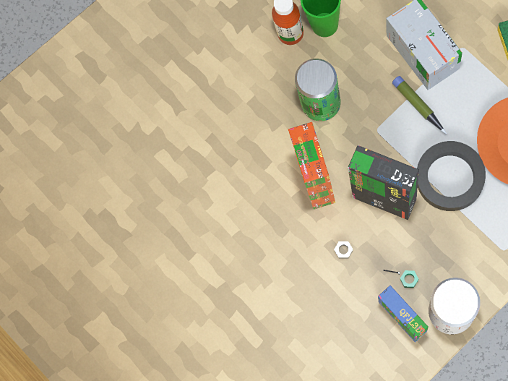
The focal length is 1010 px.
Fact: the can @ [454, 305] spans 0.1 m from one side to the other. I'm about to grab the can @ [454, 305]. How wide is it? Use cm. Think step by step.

Real size ≈ 10.0 cm (your figure)
Answer: 10.0 cm
